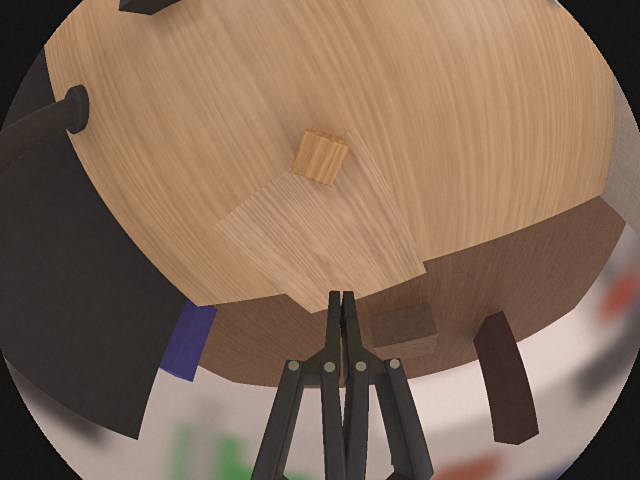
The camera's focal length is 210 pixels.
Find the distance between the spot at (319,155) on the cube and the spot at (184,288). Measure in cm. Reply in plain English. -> The distance from the spot at (319,155) on the cube to the spot at (184,288) is 42.5 centimeters.
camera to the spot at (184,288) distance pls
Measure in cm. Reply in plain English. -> Relative to the camera, the spot at (184,288) sits at a depth of 40.1 centimeters.
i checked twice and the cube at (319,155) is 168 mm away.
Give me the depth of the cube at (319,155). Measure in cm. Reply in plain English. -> Seen from the camera, the cube at (319,155) lies at a depth of 16.8 centimeters.
